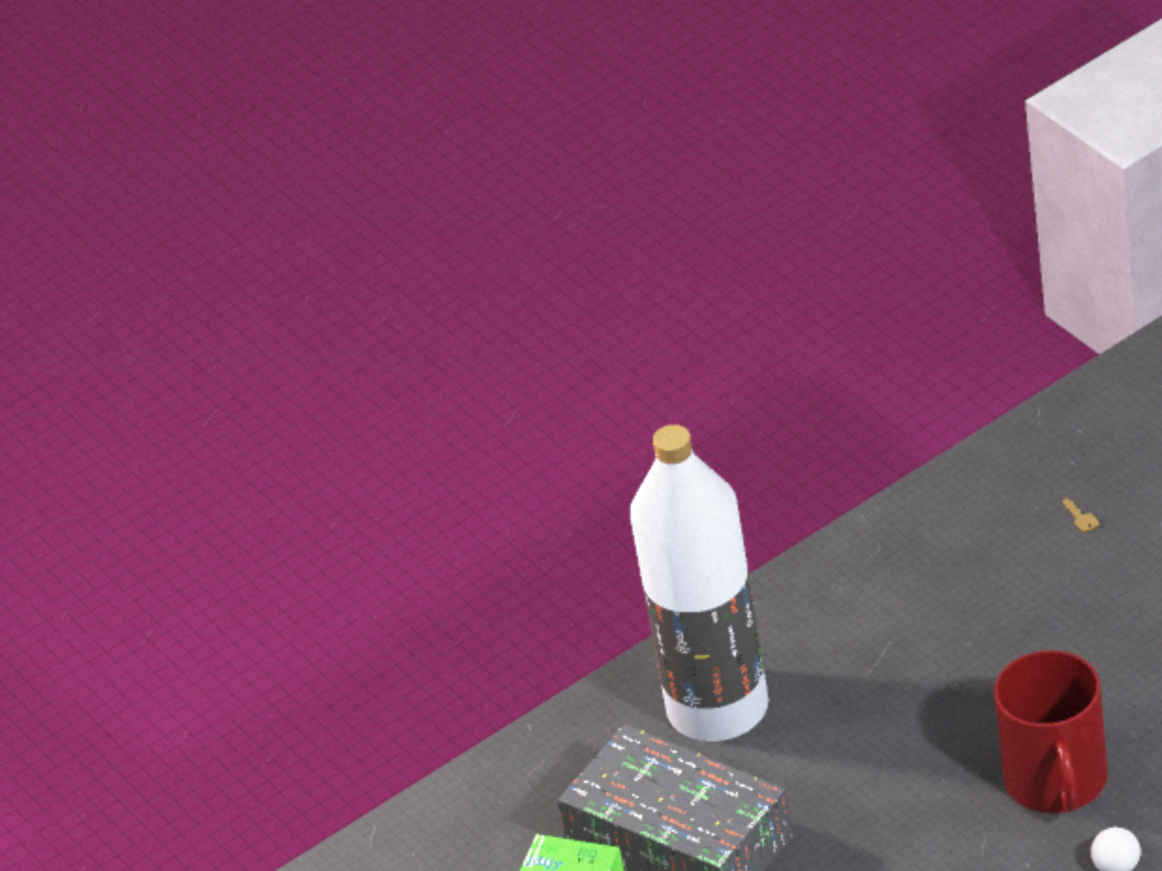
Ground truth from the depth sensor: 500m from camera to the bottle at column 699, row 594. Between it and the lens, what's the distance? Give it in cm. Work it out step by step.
500m can't be right, so I'll go by the picture.
Real span ≈ 8.7 cm
Edges: (645, 591), (749, 573)
Span in the image = √((749 - 645)² + (591 - 573)²) = 106 px
Focal length ≈ 4890 px
Distance from the camera = focal length × real span / span in the image = 4890 × 8.7 / 106 = 401.3 cm
